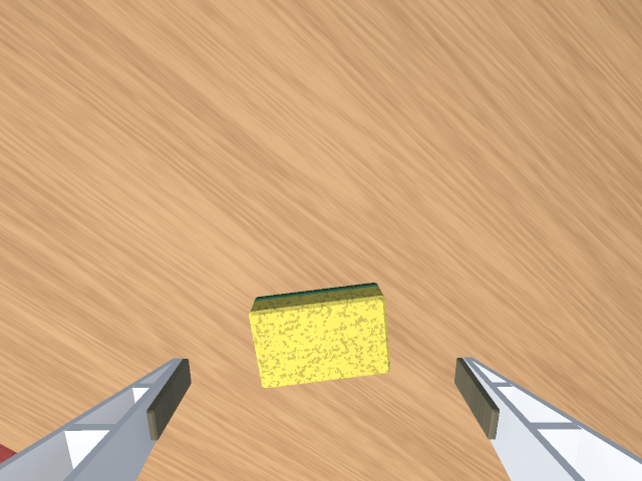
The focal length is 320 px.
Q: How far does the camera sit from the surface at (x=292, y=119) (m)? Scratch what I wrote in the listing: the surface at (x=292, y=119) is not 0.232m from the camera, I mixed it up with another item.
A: 0.198
